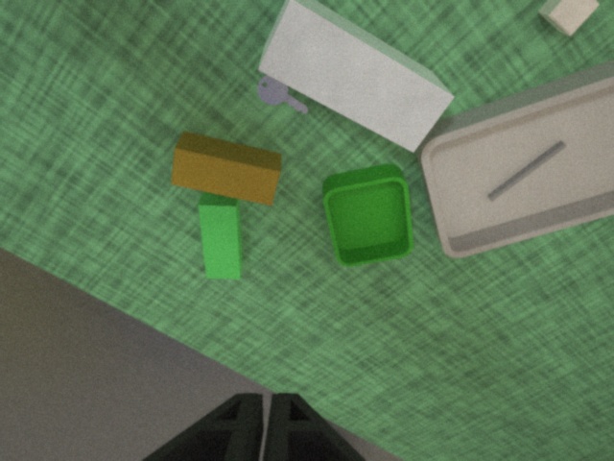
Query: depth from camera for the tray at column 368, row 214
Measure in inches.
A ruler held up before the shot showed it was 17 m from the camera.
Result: 17 m can't be right. It looks like about 16.6 in.
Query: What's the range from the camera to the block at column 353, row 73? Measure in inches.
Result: around 11.2 in
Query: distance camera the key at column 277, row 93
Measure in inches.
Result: around 13.8 in
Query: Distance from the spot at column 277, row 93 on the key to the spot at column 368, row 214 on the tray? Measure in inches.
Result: around 5.7 in
